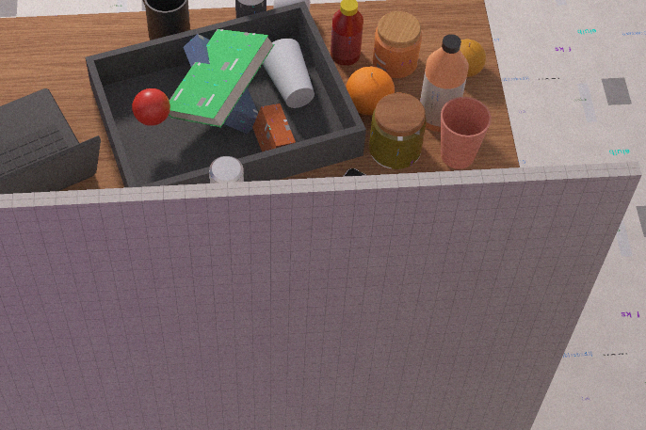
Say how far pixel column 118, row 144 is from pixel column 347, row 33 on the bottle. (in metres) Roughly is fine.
That's roughly 0.4 metres.
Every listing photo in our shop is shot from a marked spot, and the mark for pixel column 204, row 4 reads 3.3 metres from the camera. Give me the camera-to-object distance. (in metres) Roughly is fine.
That's 3.3 metres.
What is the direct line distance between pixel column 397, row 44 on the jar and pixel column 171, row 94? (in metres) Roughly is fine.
I get 0.4 metres.
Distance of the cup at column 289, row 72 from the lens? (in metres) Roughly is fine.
The depth is 2.1 metres.
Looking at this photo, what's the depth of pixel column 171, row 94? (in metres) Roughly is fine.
2.2 metres.
